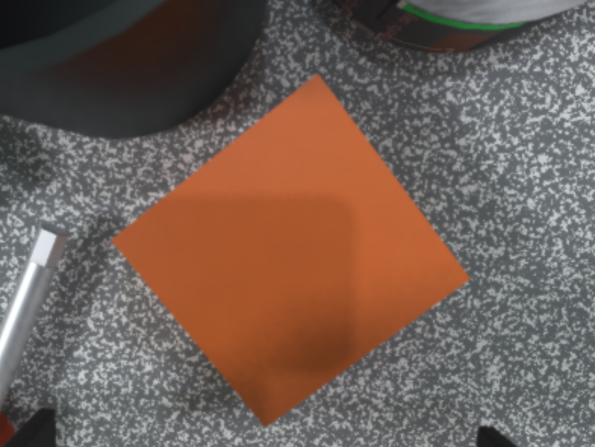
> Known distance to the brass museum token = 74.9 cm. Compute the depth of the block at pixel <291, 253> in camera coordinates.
The camera sees the block at pixel <291, 253> at a depth of 10.8 cm.
